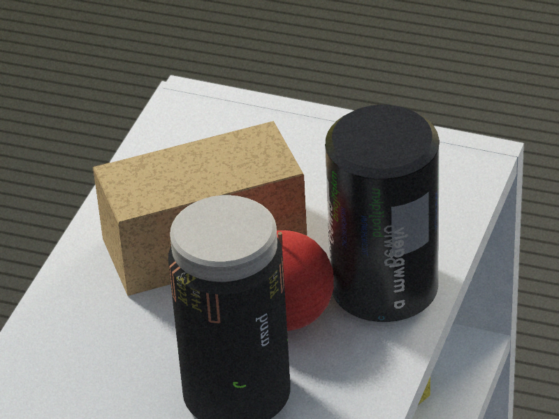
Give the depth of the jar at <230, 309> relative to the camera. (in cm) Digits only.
115.4
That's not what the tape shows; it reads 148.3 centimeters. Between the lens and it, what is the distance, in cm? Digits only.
148.3
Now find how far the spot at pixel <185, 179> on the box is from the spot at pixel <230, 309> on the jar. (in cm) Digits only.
21.1
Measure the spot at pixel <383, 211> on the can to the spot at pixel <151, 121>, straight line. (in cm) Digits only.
34.7
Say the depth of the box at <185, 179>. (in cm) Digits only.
166.8
